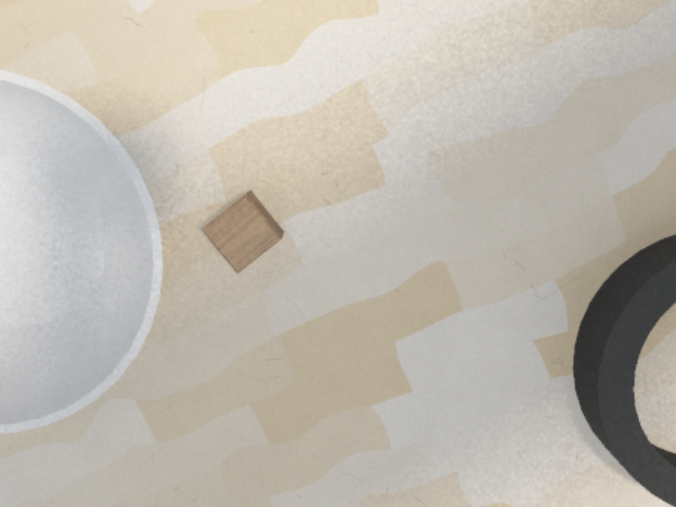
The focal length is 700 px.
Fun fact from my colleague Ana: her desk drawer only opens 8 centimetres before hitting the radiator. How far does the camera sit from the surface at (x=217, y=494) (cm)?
27.6 cm
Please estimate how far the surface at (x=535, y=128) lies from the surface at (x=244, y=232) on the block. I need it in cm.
11.1 cm
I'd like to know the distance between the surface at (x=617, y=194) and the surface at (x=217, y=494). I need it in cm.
18.9 cm
